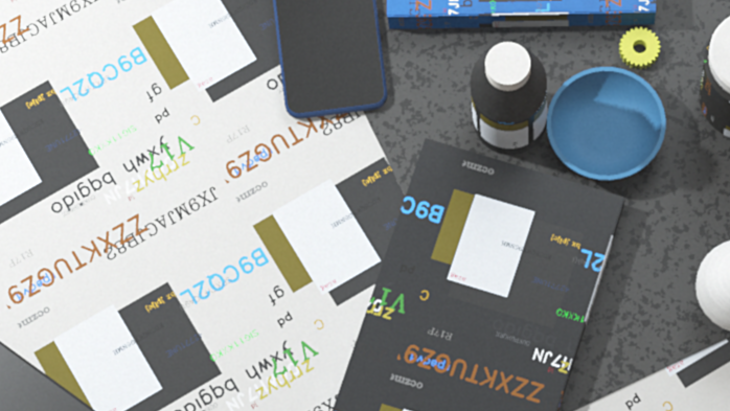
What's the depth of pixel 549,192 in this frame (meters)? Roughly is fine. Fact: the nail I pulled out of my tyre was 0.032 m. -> Roughly 2 m.
